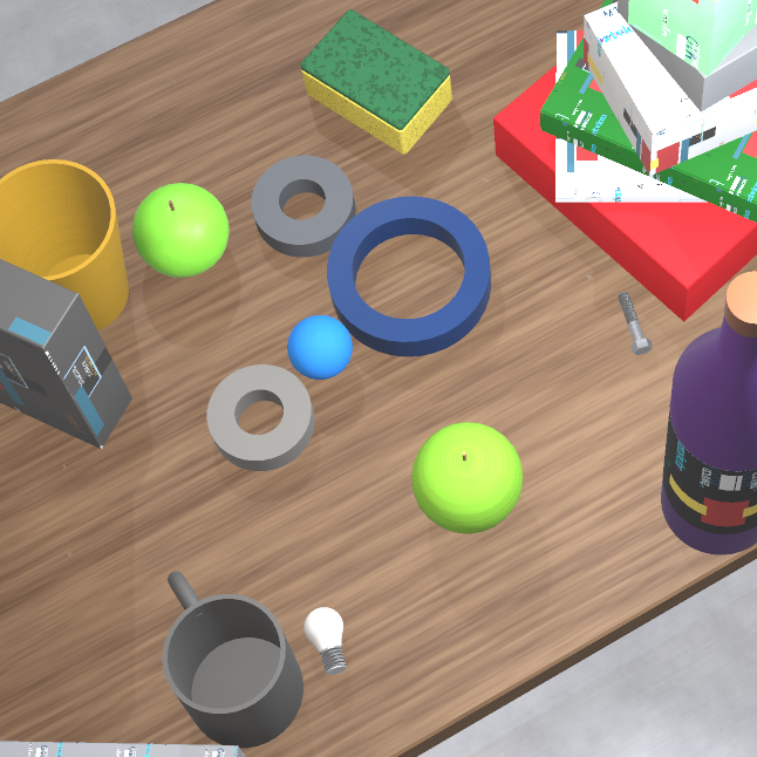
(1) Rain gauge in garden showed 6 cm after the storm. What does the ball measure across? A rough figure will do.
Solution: 4 cm
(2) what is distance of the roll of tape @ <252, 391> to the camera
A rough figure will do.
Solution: 132 cm
